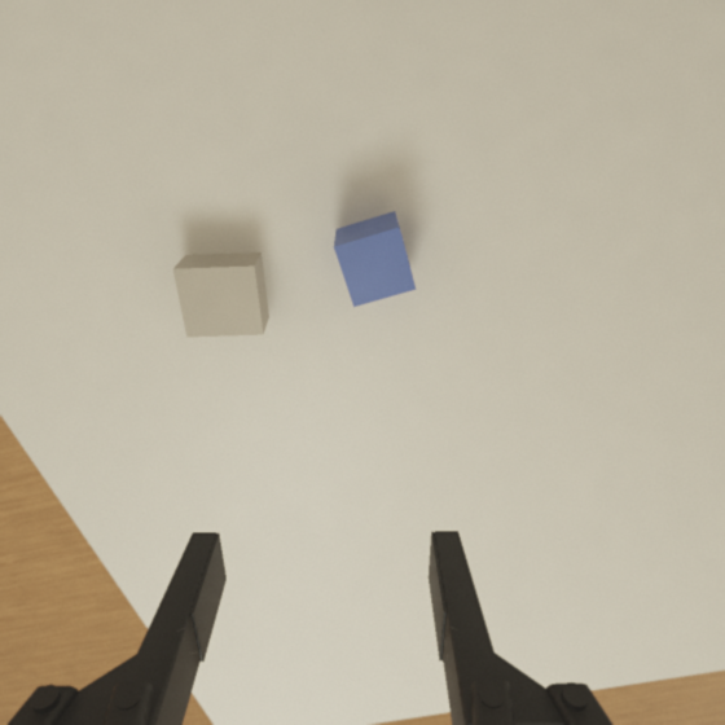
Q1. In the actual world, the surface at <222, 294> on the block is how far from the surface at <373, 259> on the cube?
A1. 4.1 in

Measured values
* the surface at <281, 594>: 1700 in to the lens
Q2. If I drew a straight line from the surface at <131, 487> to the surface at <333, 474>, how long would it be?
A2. 6.9 in

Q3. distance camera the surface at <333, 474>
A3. 18.8 in

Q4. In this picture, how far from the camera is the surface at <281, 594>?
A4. Roughly 21.6 in. The 1700 in figure must have the wrong number or unit.

